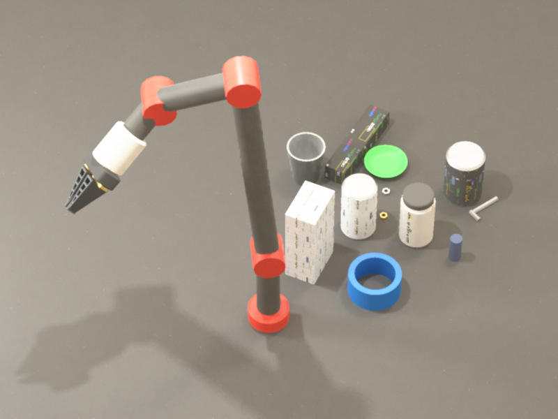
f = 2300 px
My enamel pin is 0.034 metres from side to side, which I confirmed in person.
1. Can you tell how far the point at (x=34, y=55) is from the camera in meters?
4.65
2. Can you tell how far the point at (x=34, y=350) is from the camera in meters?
4.18
